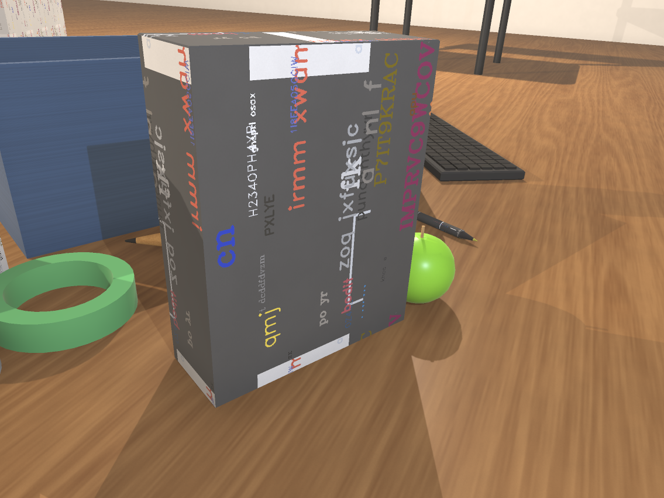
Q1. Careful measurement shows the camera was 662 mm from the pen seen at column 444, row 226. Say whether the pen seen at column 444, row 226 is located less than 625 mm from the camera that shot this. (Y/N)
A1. N

